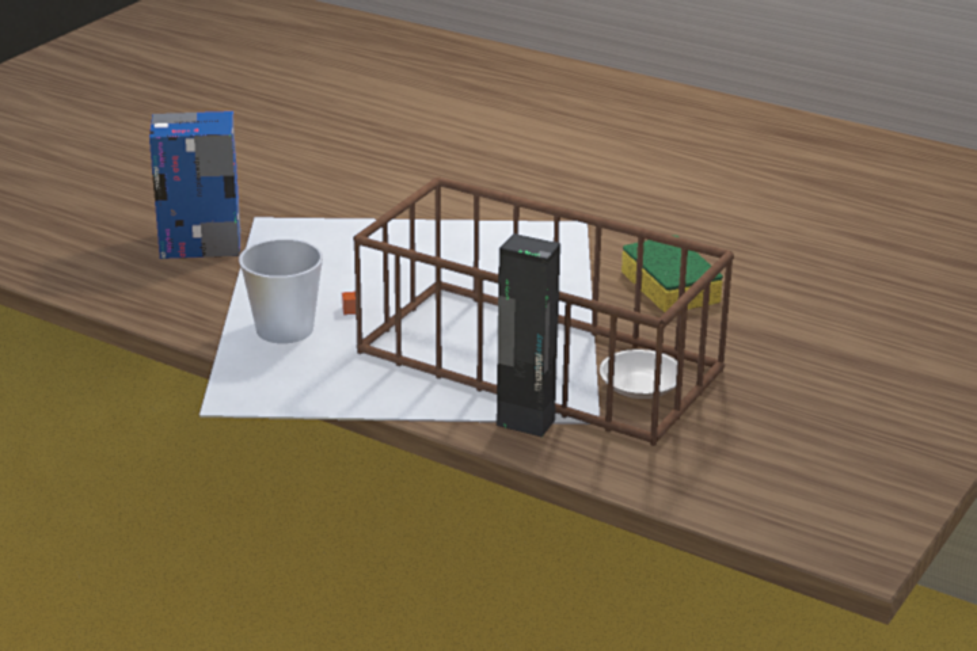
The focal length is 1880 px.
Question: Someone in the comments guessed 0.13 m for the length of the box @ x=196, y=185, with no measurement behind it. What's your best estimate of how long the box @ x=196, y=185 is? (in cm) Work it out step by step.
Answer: Distance from the camera ≈ 219.2 cm
Endpoints: (190, 113), (199, 257)
Size in the image = sqrt((199 - 190)^2 + (257 - 113)^2) = 144 px
True size = distance from the camera * size in the image / focal length = 219.2 * 144 / 1880 = 16.8 cm
